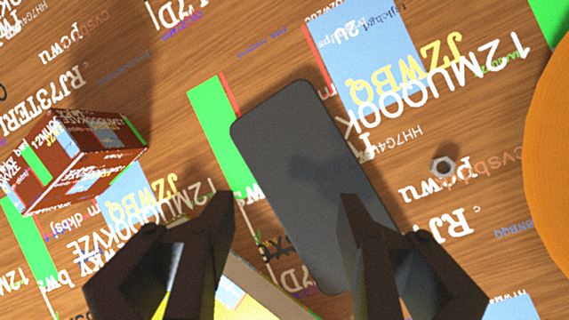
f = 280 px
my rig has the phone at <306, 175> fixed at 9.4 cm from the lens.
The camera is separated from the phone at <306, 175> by 9.4 cm.
